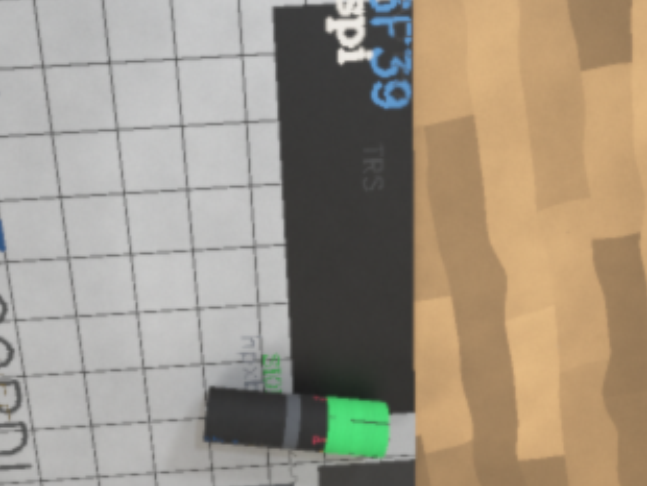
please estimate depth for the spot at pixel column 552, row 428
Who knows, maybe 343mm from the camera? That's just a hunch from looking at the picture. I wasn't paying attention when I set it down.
Roughly 275mm

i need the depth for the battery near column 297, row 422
Roughly 238mm

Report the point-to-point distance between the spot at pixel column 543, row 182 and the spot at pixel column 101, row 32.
Roughly 172mm

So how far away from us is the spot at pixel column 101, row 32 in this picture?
Roughly 214mm

